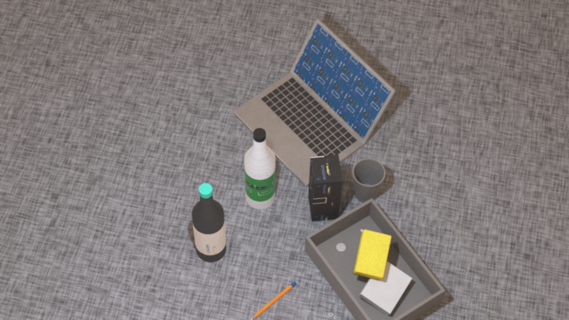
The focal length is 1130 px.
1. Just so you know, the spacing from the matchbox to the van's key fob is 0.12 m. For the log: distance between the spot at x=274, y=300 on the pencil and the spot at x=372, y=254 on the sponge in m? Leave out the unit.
0.26
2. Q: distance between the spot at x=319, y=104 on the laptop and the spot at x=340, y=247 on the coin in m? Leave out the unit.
0.43
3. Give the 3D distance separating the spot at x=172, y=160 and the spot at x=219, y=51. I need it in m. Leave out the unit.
0.37
